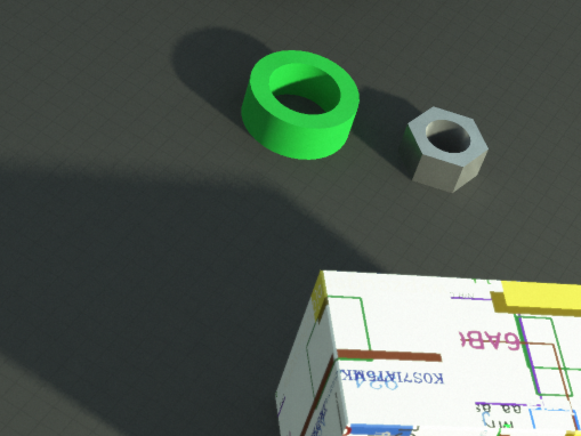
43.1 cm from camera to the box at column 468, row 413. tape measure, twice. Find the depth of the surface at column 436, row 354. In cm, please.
44.2

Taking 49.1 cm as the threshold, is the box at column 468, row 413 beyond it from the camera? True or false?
false

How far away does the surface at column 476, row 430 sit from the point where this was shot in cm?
42.9

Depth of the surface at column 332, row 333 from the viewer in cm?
43.9

